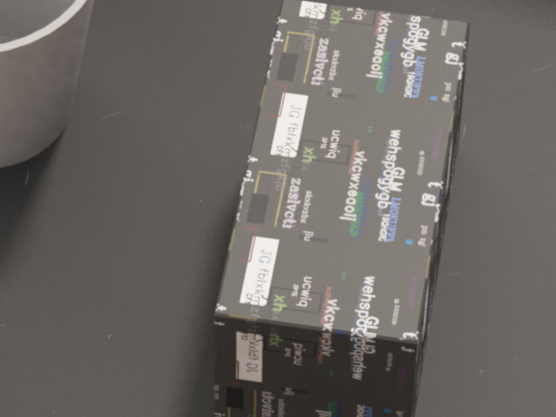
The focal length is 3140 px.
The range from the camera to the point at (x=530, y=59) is 43.6 inches.
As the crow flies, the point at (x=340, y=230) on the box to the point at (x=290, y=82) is 2.4 inches.
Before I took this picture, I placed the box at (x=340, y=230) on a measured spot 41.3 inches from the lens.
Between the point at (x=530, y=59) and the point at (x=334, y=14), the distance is 4.4 inches.
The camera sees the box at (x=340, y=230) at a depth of 41.3 inches.
